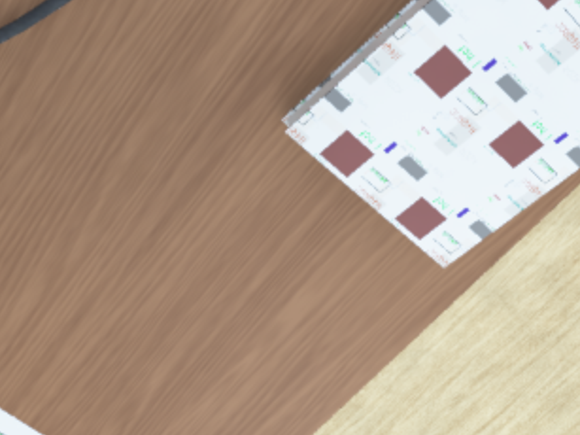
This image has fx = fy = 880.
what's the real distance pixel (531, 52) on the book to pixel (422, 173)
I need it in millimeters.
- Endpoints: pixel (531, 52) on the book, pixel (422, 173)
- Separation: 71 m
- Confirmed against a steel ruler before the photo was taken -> About 71 mm, going by the photo. Is 71 m a typo?
